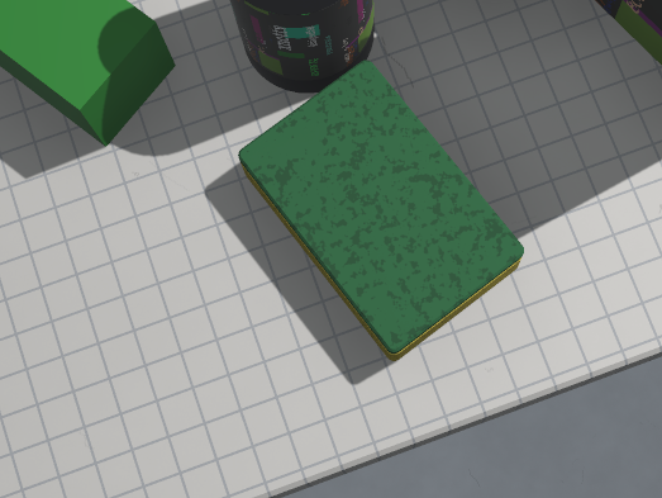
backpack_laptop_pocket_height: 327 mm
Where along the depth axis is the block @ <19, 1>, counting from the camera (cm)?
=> approx. 50.4 cm
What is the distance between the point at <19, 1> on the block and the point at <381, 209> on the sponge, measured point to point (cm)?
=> approx. 16.5 cm
